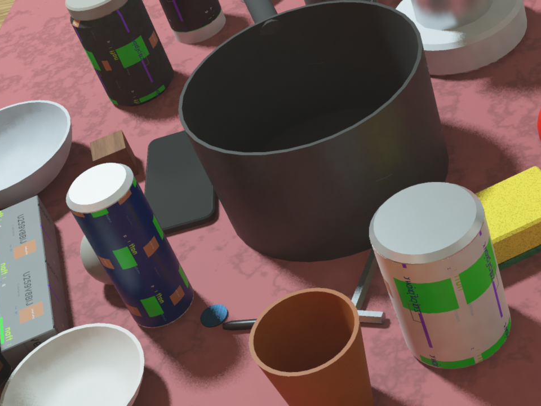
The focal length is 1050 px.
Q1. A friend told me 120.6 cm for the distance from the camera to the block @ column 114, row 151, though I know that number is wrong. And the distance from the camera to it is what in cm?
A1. 97.8 cm.

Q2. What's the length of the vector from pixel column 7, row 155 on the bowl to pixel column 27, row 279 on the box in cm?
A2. 25.1 cm.

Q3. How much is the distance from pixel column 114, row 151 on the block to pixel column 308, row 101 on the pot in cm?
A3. 18.7 cm.

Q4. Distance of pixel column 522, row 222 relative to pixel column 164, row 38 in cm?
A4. 56.3 cm.

